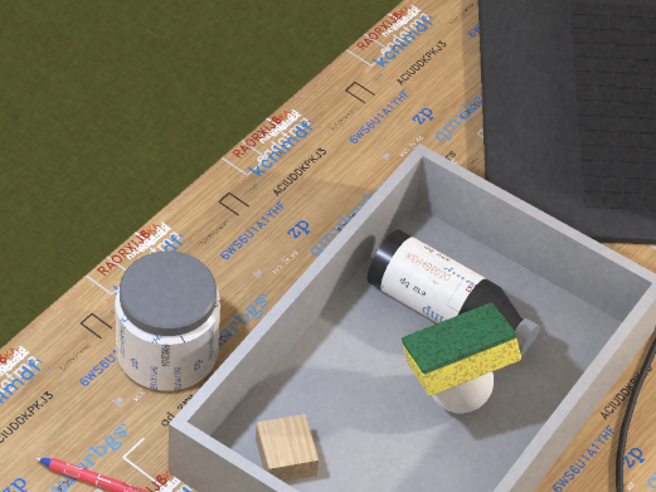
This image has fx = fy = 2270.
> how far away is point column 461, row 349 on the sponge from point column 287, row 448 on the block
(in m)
Estimated: 0.17 m.
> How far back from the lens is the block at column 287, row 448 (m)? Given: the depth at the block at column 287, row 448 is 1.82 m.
That's given as 1.82 m.
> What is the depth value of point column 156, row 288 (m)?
1.83 m.
